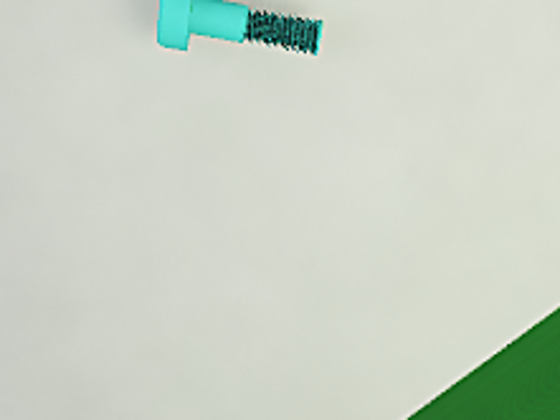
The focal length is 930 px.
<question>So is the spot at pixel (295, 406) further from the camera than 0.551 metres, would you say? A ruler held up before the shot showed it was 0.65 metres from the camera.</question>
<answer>Yep</answer>
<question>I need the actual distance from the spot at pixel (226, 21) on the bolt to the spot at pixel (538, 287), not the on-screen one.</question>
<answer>It comes to 0.272 metres.</answer>
